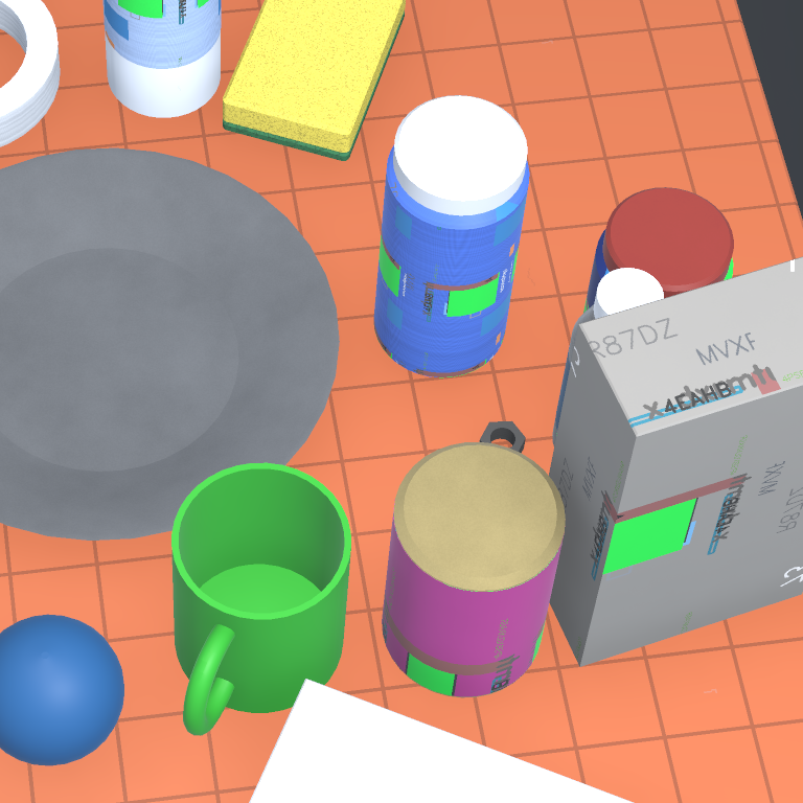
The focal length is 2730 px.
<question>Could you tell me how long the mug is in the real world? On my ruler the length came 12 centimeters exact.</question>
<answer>12 centimeters.</answer>
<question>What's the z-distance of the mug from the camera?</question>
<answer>Around 131.1 centimeters.</answer>
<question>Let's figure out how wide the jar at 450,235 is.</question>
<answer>Around 6.5 centimeters.</answer>
